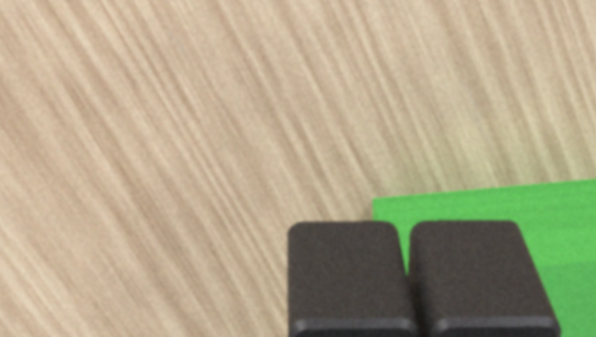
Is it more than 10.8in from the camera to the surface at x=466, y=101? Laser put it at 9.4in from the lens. No
